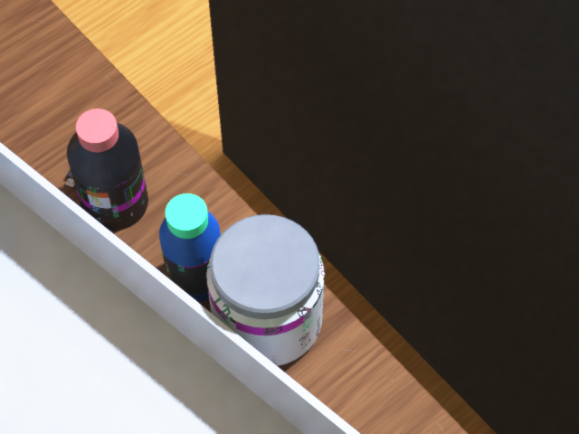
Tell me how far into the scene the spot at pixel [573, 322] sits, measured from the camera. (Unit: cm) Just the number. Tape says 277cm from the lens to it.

277

